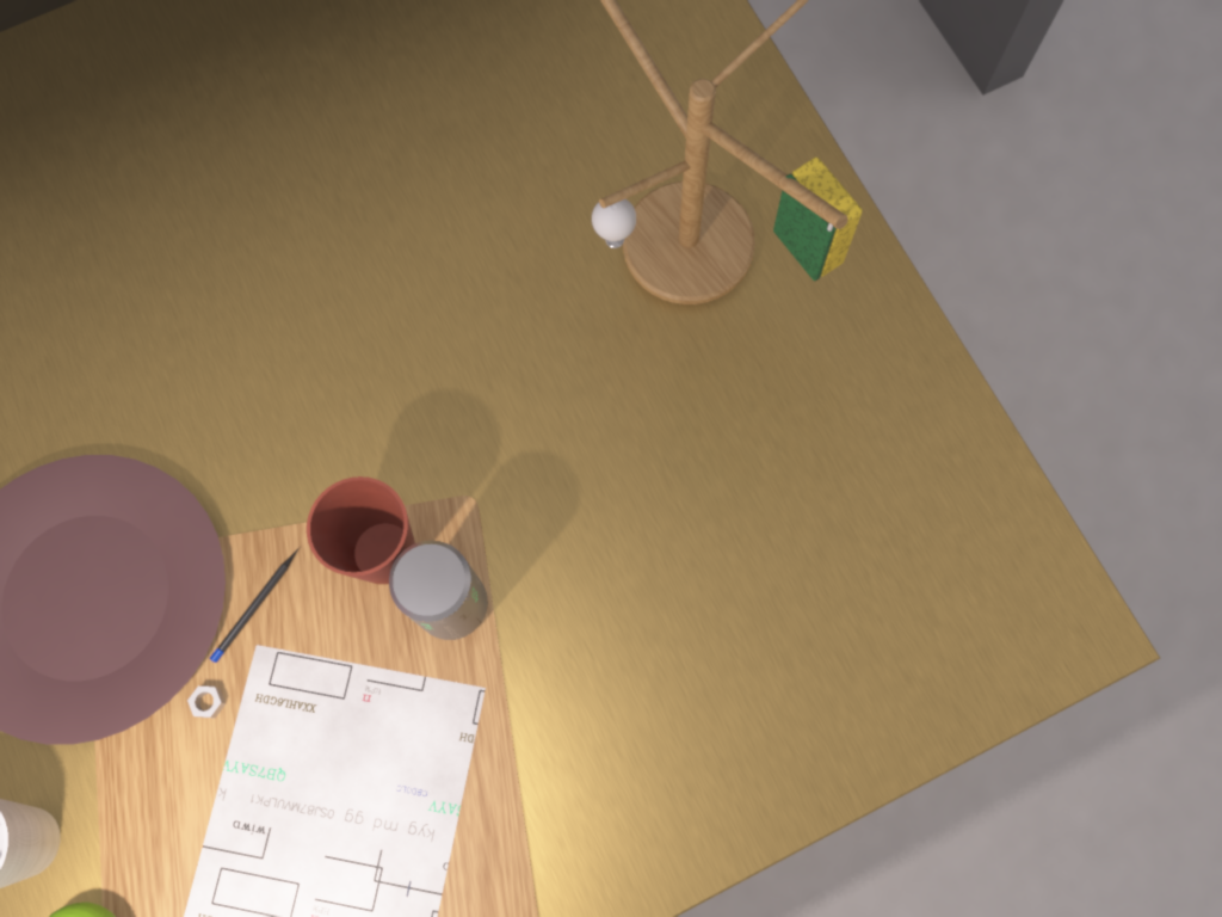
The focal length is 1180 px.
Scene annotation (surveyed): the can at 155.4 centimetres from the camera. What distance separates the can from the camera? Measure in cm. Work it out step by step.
Distance ≈ 155.4 cm (given)
So the depth is 155.4 cm.
